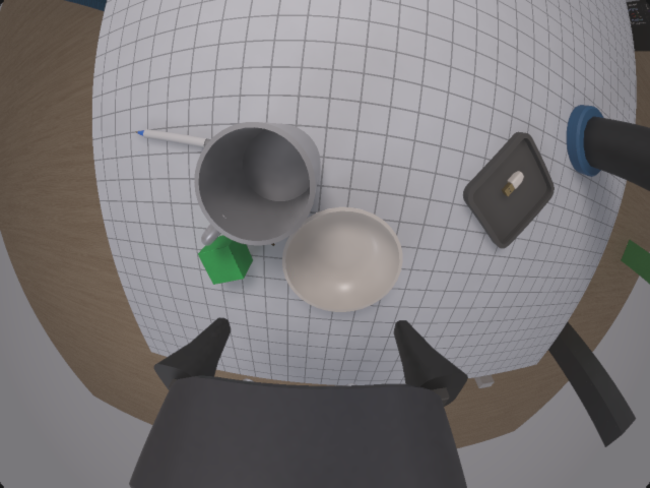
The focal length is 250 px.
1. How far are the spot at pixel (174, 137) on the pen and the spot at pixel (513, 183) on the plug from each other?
Estimated: 32.8 centimetres.
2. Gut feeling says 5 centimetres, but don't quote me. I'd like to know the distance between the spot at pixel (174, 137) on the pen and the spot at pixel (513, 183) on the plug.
It comes to 32.8 centimetres.
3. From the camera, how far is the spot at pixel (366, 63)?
Roughly 16.9 centimetres.
